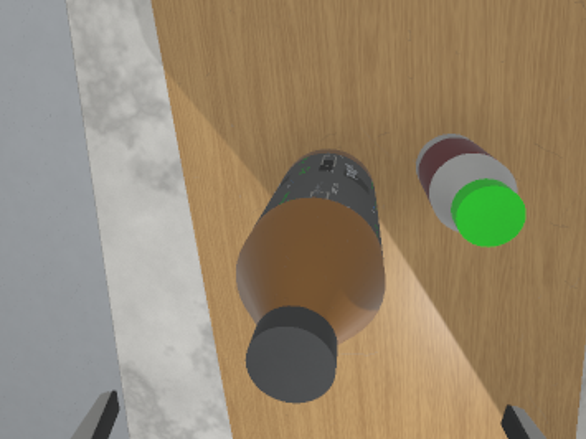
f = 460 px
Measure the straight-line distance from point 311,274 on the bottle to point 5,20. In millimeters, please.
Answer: approx. 1479 mm
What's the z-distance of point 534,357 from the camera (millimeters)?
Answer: approx. 359 mm
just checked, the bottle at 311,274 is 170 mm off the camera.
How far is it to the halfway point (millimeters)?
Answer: 85 mm
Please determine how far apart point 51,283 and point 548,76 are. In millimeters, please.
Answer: approx. 1579 mm
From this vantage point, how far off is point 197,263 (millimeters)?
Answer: approx. 362 mm
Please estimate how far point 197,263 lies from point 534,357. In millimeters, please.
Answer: approx. 262 mm
